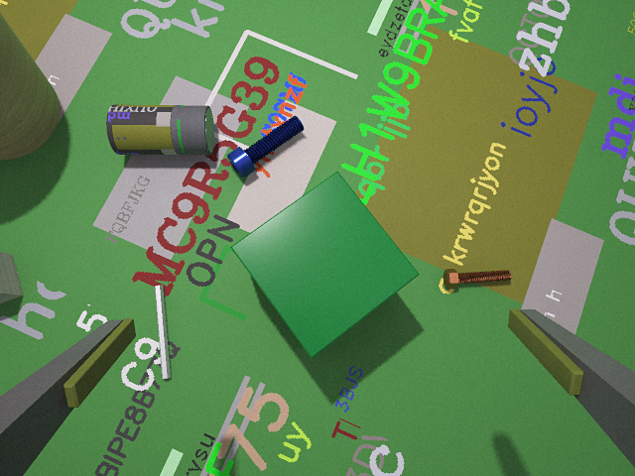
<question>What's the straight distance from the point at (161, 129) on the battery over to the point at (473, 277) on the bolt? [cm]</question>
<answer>18</answer>
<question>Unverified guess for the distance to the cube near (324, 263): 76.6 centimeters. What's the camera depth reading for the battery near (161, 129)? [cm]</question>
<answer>22.4</answer>
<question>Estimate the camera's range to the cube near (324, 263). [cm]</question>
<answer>18.2</answer>
